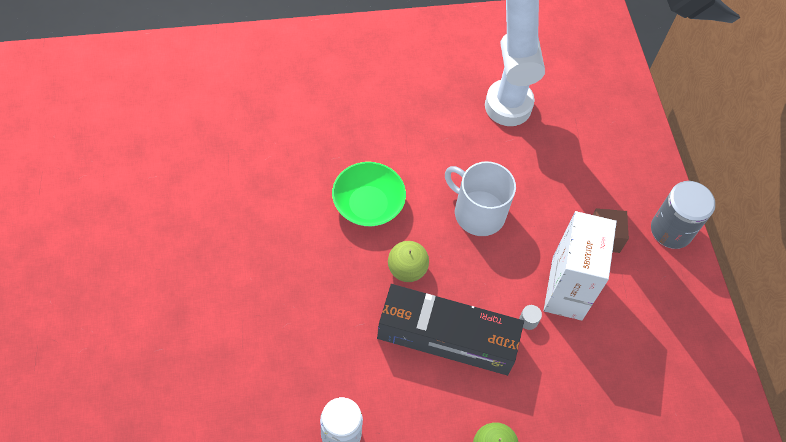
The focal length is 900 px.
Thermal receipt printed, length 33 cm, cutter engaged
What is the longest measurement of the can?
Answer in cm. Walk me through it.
Depth ≈ 149.9 cm
Endpoints: (663, 244), (702, 185)
Size in pixels = sqrt((702 - 663)^2 + (244 - 185)^2) = 71 px
Real size = depth * size in pixels / focal length = 149.9 * 71 / 900 = 11.8 cm
